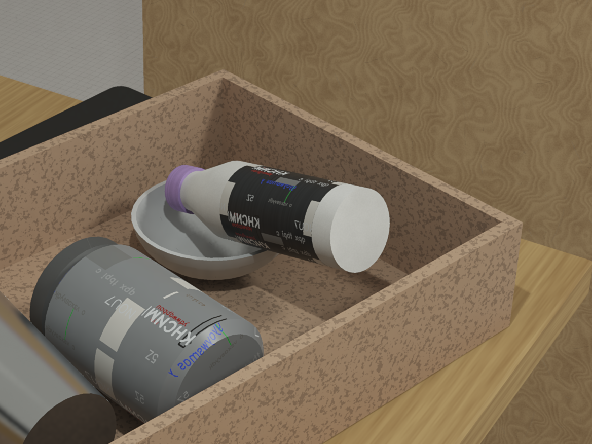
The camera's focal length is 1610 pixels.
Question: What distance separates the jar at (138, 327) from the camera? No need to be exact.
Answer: approximately 33 inches

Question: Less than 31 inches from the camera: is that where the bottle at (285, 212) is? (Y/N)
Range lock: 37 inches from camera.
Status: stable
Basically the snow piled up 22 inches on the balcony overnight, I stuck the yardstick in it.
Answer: N

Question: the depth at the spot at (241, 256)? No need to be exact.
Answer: approximately 39 inches

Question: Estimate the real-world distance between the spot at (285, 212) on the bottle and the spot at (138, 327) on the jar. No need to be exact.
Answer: approximately 5 inches

